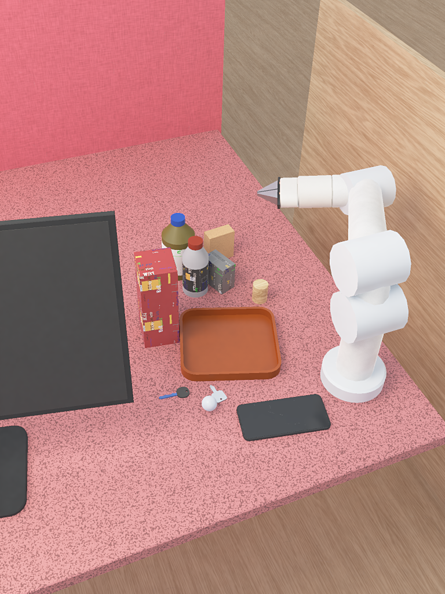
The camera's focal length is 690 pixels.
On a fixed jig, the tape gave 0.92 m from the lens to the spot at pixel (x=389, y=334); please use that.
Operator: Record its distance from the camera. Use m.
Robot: 0.92 m.
